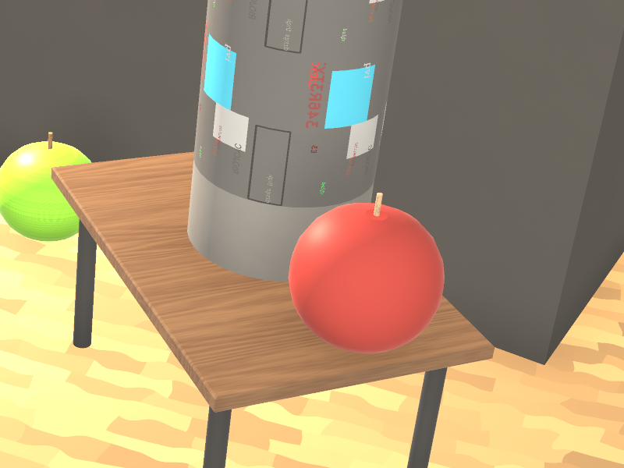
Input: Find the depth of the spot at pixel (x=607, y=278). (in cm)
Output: The depth is 94.1 centimetres.
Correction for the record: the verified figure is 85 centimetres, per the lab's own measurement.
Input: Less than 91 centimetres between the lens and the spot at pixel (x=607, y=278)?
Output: Yes
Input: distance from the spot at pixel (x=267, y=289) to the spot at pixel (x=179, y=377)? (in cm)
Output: 11.3 centimetres
